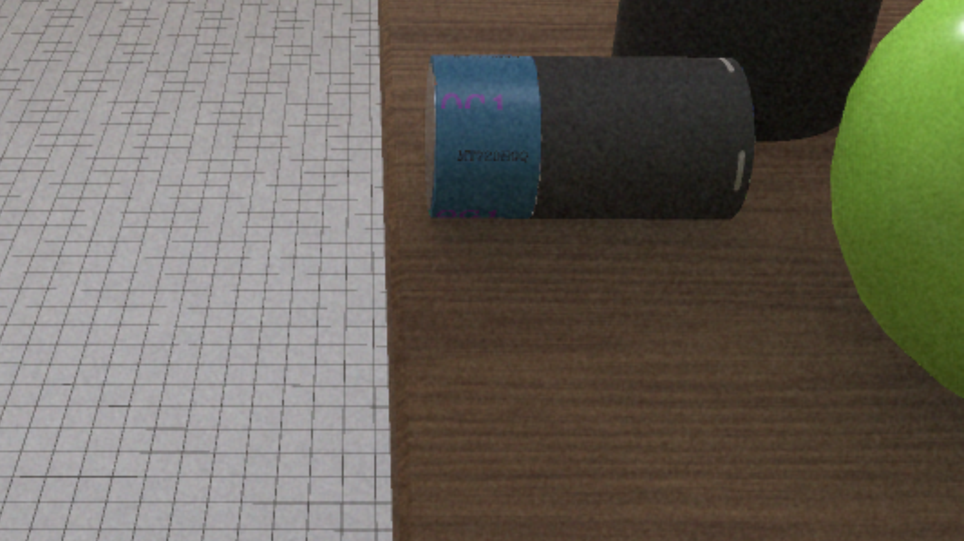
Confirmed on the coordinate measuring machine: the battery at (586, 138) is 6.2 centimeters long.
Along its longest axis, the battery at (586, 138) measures 6.2 centimeters.
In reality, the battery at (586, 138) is 3.2 centimeters wide.
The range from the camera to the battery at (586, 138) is 22 centimeters.
